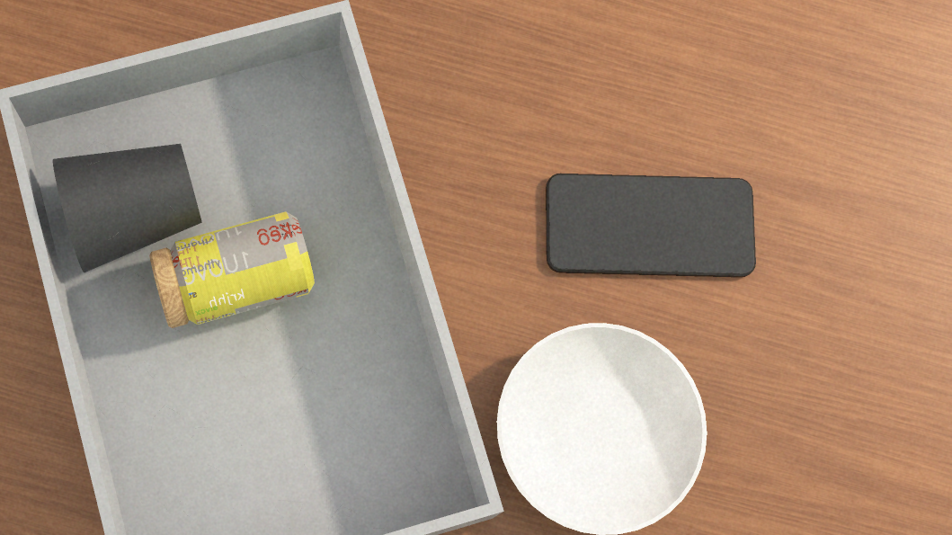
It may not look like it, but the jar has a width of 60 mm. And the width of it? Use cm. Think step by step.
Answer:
Actual size ≈ 6.0 cm (given)
No estimate is needed, so the answer is 6.0 cm.
